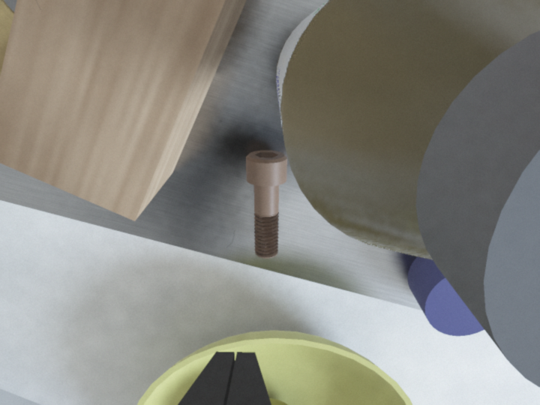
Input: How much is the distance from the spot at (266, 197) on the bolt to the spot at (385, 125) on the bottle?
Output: ~0.128 meters
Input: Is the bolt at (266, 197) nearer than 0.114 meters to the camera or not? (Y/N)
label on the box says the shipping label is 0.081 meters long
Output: N
